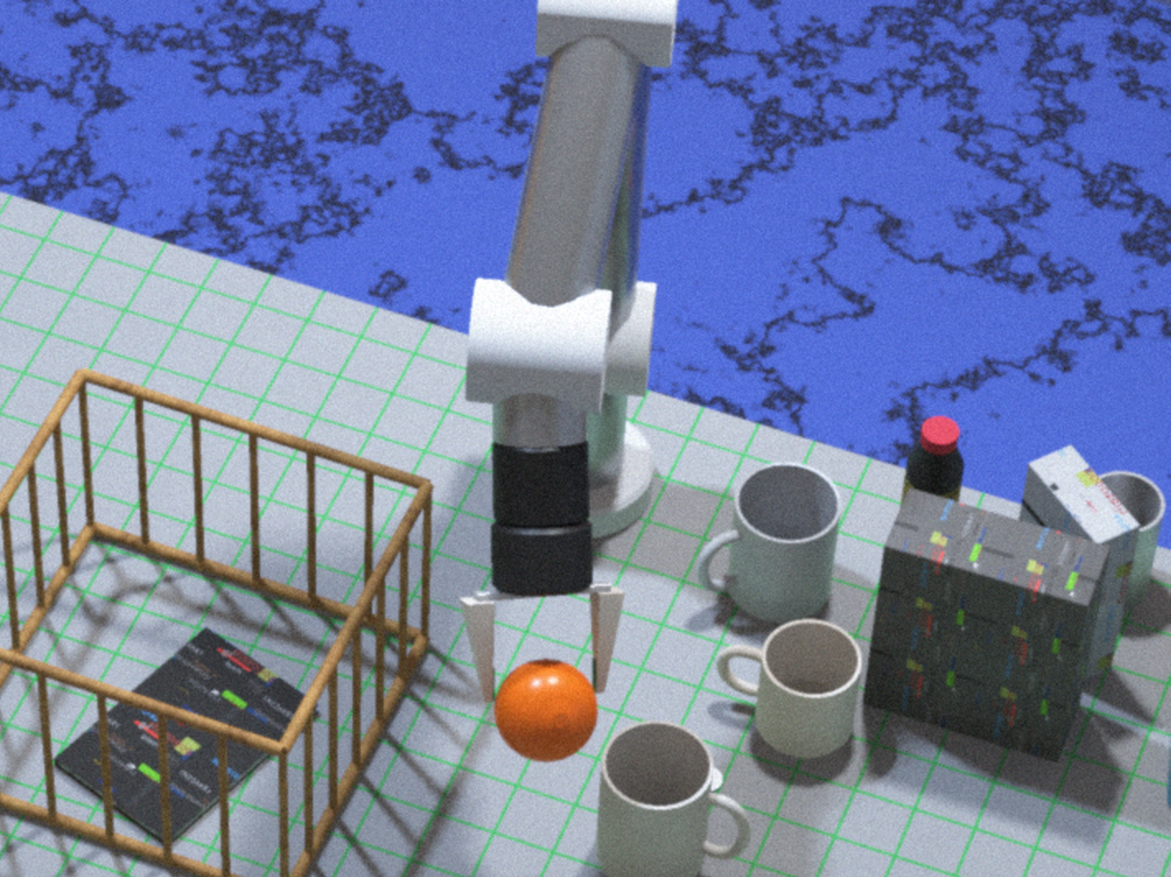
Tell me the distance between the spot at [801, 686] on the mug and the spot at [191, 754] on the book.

0.5 meters

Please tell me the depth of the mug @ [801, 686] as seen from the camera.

3.78 meters

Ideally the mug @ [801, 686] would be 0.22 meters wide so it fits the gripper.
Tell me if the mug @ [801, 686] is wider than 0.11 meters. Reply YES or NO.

NO

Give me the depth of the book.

3.73 meters

